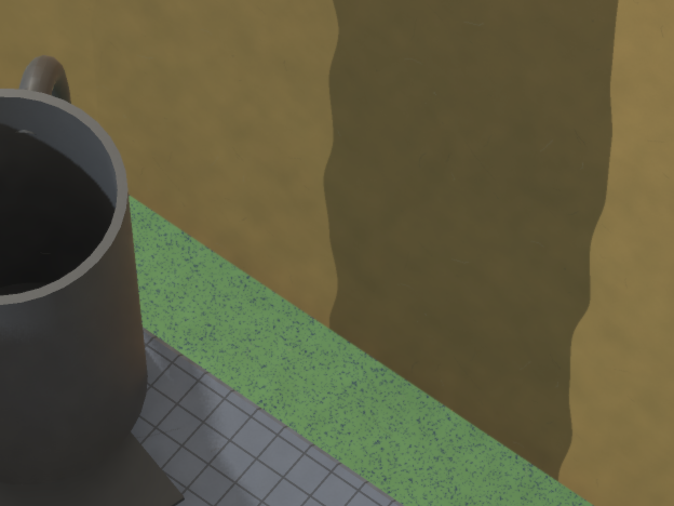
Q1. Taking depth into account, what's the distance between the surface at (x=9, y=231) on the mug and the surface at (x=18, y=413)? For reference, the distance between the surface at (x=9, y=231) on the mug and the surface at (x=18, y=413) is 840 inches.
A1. About 2.8 inches, going by the photo. Is 840 inches a typo?

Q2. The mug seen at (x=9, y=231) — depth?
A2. 39.7 inches

